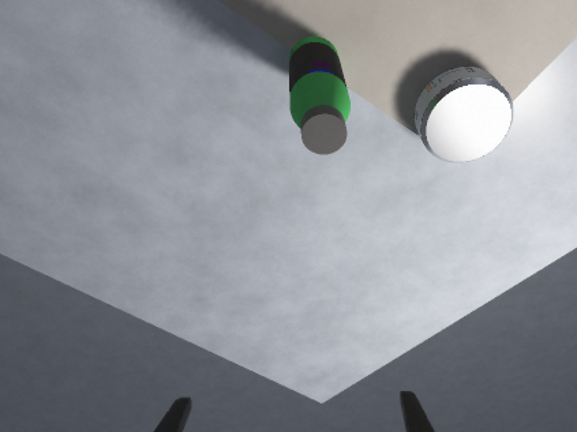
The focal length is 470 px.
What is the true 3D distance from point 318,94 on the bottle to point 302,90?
15mm
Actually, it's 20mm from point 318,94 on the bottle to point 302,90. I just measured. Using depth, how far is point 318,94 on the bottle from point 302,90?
20mm
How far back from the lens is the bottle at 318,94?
431mm
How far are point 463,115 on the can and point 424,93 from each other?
54mm
